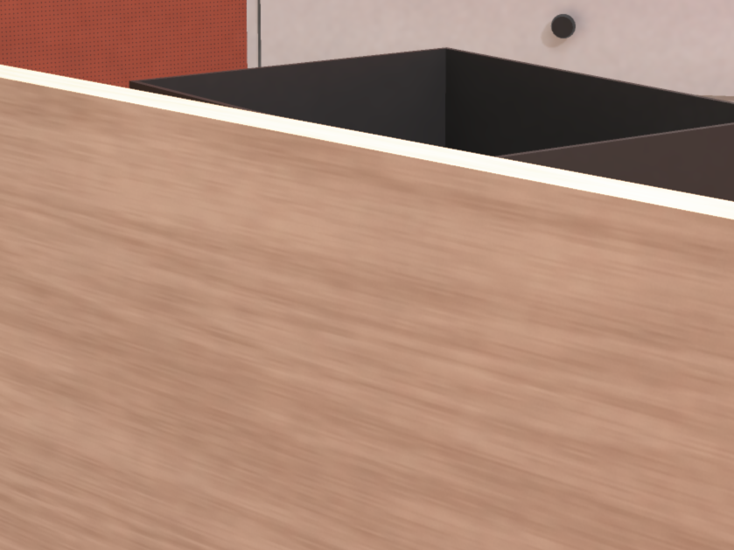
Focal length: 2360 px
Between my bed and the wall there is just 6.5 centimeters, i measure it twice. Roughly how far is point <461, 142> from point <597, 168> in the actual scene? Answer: ~41.8 centimeters
